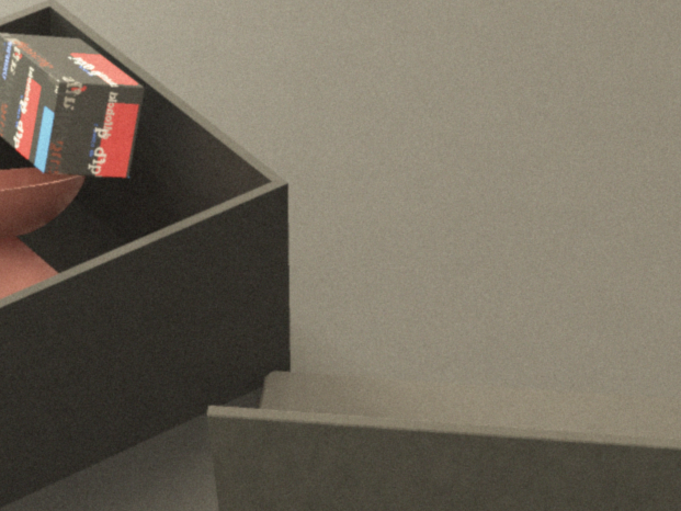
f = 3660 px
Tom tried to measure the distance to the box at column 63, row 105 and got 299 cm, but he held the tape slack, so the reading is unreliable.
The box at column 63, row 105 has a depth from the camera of 256 cm.
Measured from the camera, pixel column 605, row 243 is 278 cm away.
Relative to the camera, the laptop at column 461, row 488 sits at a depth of 236 cm.
